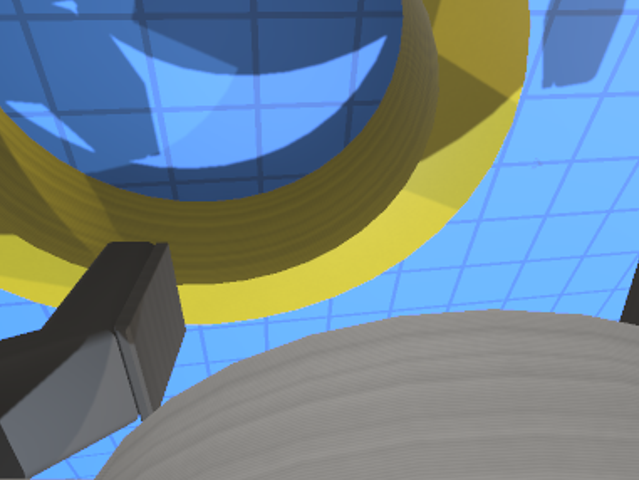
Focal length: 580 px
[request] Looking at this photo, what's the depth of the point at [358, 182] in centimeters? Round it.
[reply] 12 cm
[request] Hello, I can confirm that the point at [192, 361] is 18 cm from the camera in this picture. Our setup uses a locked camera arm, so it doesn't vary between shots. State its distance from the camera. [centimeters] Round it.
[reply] 18 cm
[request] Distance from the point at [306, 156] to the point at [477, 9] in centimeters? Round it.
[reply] 5 cm
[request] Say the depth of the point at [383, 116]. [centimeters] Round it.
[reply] 12 cm
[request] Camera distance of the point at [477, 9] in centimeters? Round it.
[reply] 8 cm
